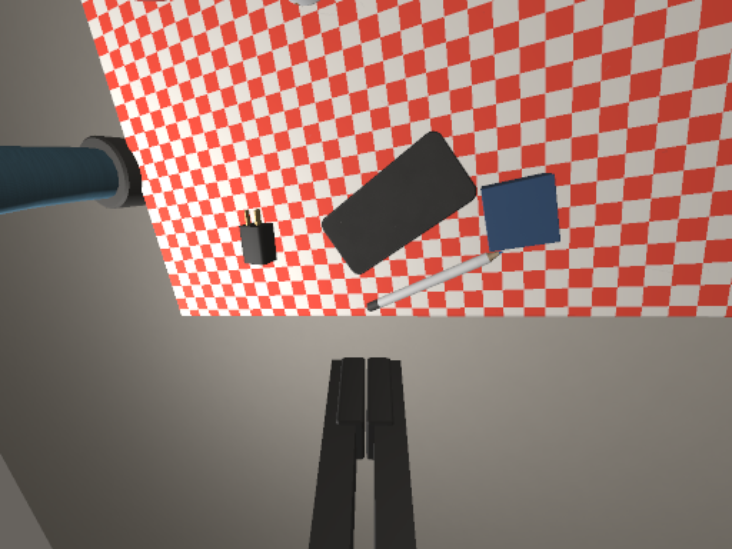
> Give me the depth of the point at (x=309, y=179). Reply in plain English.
Approximately 339 mm.
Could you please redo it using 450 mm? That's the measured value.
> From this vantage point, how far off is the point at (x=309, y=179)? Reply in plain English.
450 mm.
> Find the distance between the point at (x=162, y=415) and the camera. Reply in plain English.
2584 mm from the camera.
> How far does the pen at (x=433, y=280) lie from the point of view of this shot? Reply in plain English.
419 mm.
